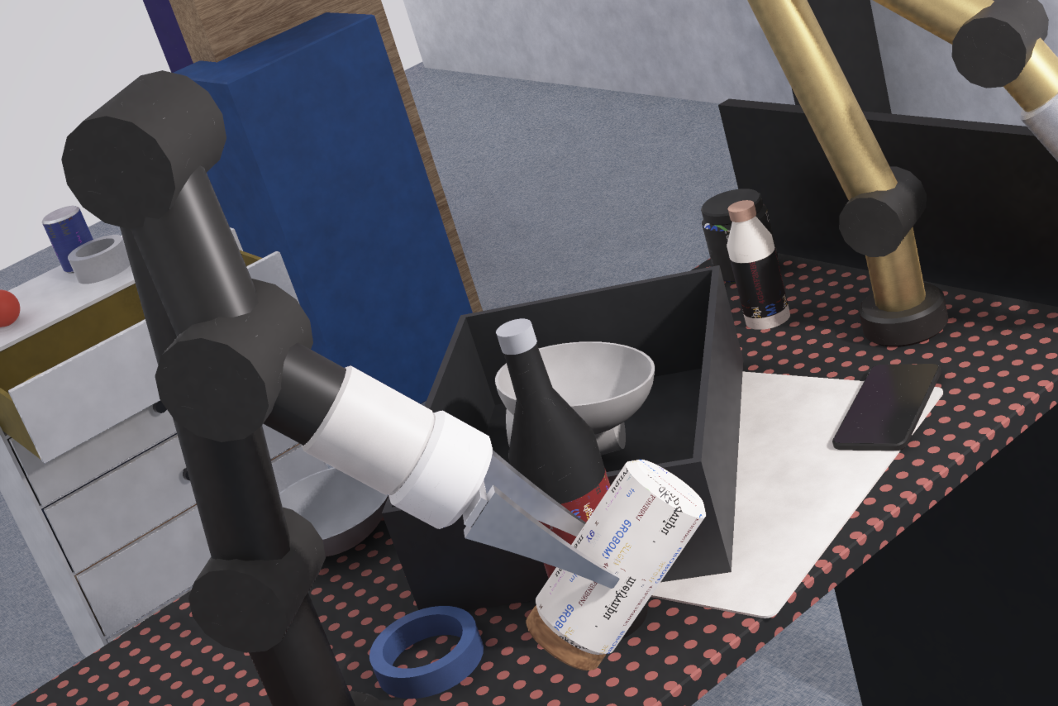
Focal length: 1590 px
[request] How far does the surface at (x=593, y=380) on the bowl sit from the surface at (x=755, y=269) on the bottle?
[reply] about 0.3 m
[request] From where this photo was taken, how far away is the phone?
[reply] about 1.6 m
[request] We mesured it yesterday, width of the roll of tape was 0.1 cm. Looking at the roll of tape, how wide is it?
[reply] Roughly 0.1 m. The 0.1 cm figure must have the wrong number or unit.
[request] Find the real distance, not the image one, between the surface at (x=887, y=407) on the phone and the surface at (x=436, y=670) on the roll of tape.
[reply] about 0.5 m
